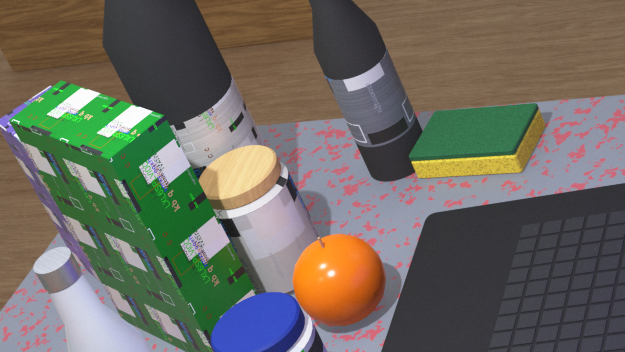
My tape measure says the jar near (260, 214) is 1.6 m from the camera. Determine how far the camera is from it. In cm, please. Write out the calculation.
Distance = 160.0 cm (given)
There's nothing to calculate: the depth is 160.0 cm.
